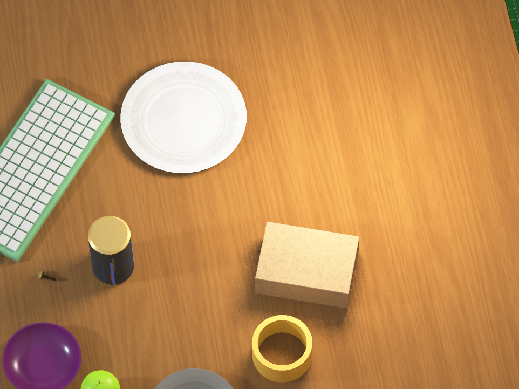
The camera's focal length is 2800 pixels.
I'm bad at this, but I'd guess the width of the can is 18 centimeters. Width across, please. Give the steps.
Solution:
Depth ~ 432.8 cm
Opposite edges: (90, 253), (131, 247)
Size in the image = sqrt((131 - 90)**2 + (253 - 247)**2) = 41 px
True size = depth * size in the image / focal length = 432.8 * 41 / 2800 = 6.3 cm
